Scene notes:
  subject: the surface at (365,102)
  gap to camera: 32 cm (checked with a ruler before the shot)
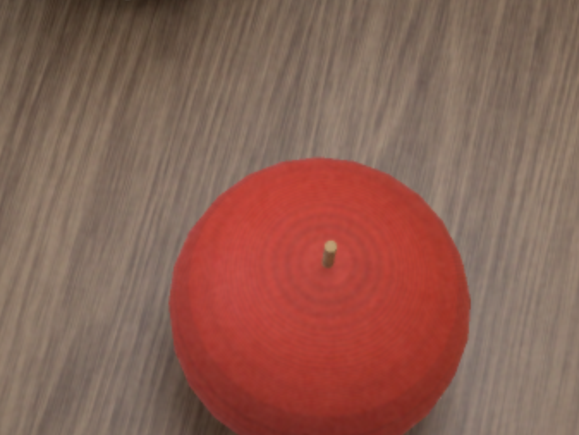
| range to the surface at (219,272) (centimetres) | 26 |
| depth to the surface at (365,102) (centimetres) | 32 |
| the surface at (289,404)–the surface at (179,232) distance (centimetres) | 6 |
